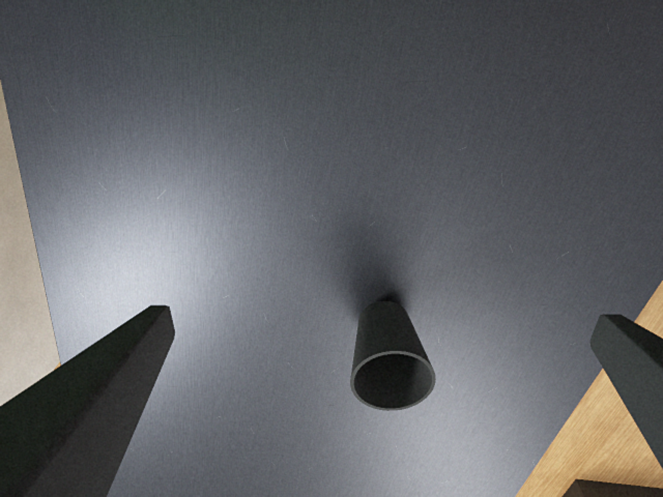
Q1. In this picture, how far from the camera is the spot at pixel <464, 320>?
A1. The spot at pixel <464, 320> sits about 16.9 in away.

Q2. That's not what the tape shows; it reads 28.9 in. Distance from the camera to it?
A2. 28.9 in from the camera.

